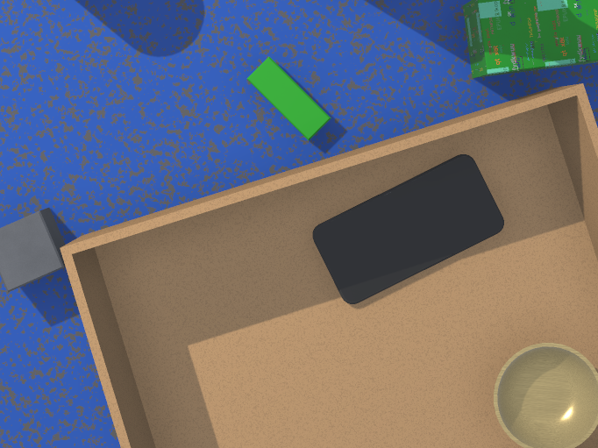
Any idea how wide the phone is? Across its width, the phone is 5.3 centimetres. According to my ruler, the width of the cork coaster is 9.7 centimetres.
5.3 centimetres

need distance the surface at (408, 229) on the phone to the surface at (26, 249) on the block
~22.9 centimetres

